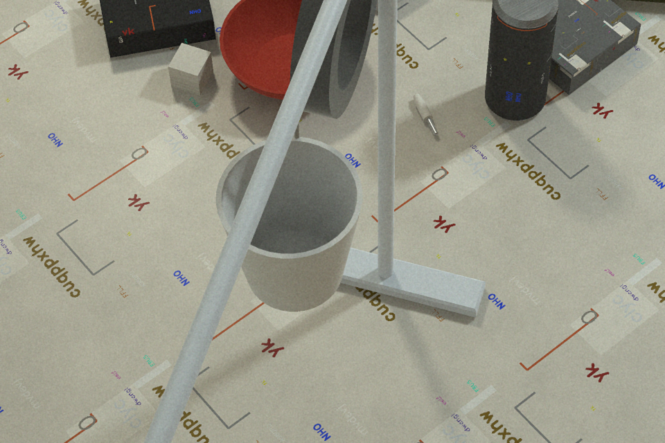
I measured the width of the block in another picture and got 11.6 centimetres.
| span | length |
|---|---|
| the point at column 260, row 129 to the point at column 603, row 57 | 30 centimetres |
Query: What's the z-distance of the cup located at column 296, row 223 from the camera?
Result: 101.7 centimetres
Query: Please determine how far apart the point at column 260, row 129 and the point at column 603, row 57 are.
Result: 30 centimetres
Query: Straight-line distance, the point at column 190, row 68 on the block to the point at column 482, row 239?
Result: 29.1 centimetres
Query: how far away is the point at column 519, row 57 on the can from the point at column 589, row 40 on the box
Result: 11.3 centimetres
